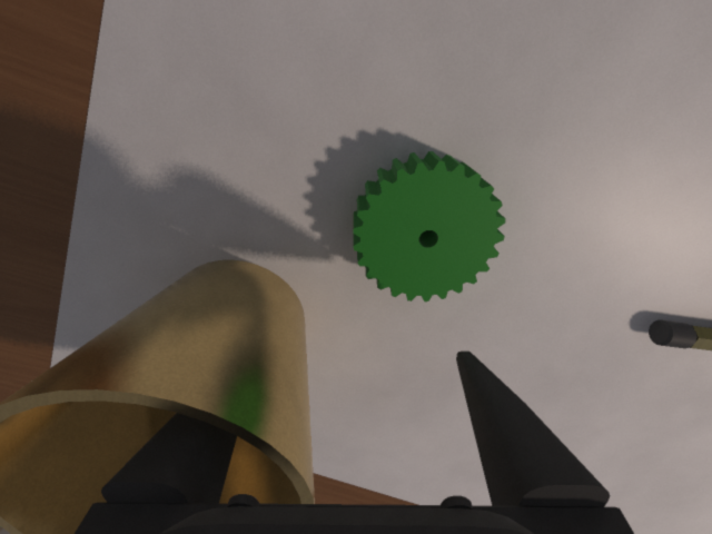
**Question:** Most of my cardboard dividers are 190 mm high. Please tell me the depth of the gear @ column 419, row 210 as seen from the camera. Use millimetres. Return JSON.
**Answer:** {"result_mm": 109}

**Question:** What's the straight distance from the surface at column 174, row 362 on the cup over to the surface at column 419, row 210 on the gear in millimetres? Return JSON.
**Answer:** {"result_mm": 78}

